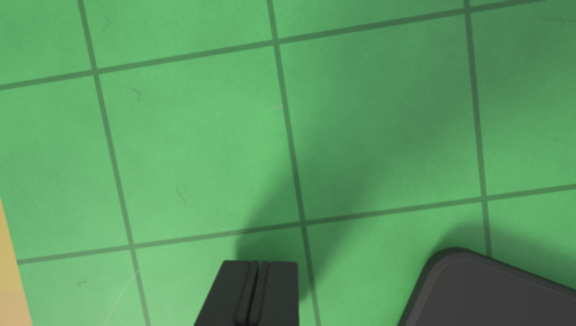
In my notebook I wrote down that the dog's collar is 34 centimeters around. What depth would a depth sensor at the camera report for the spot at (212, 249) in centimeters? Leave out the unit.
11.6
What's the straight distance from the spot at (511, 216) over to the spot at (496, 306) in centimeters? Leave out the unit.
2.7
